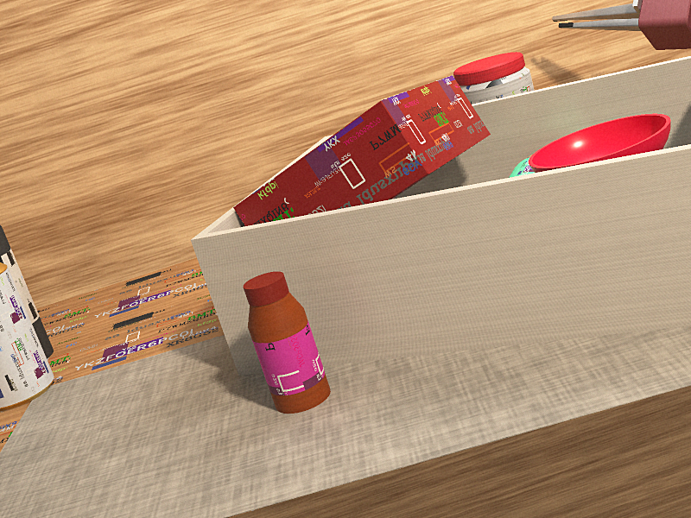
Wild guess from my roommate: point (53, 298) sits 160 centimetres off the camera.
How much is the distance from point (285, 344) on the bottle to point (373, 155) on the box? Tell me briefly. 16.5 centimetres
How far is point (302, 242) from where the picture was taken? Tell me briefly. Close to 69.7 centimetres.
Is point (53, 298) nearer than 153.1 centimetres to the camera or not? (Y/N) Y
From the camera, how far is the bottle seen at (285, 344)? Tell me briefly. The bottle seen at (285, 344) sits about 65.3 centimetres away.
